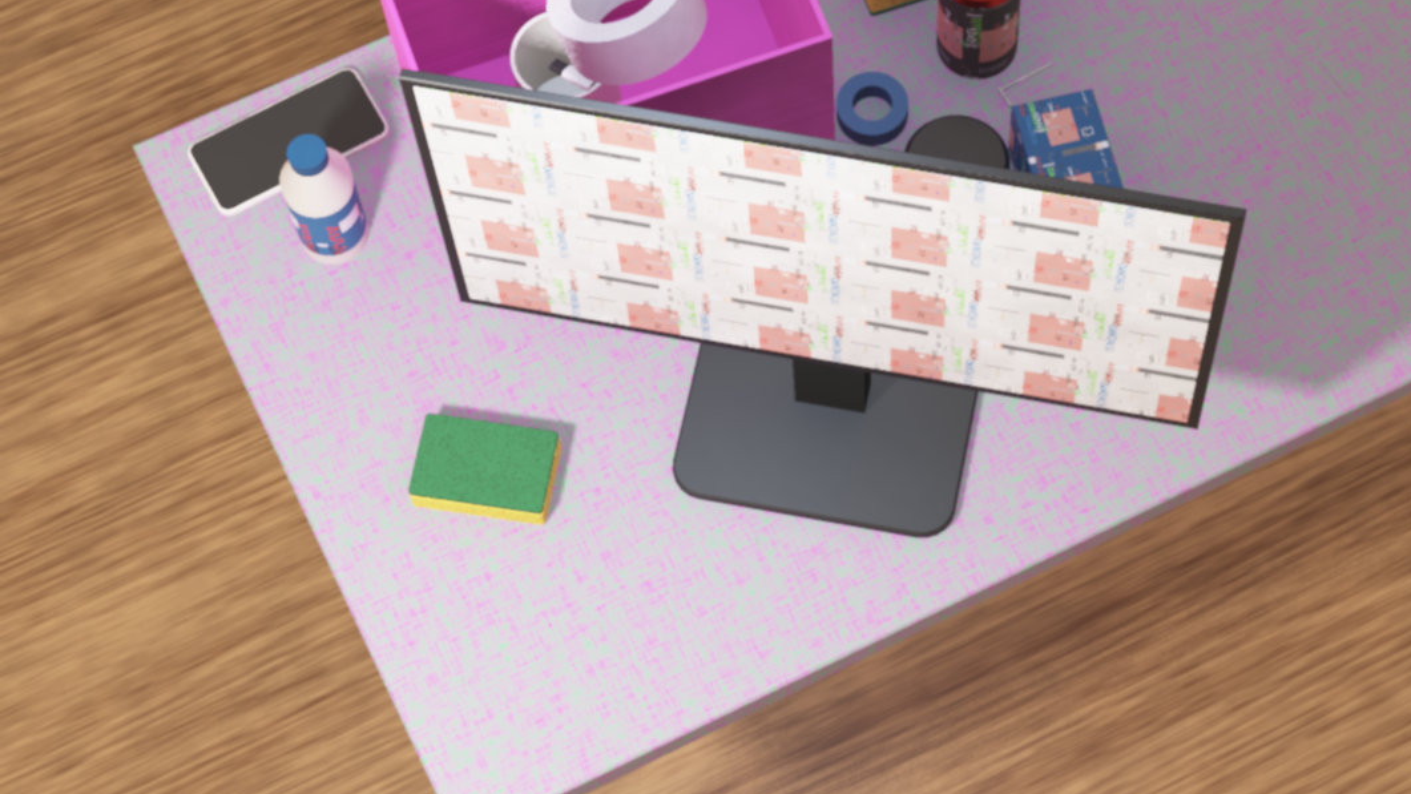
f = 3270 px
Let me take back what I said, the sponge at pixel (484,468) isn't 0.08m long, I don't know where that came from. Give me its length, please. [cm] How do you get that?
Depth ≈ 248.6 cm
Edge pixels: (415, 458), (553, 479)
Apparent span = √((553 - 415)² + (479 - 458)²) = 140 px
Actual span = depth · apparent span / focal length = 248.6 · 140 / 3270 = 10.6 cm
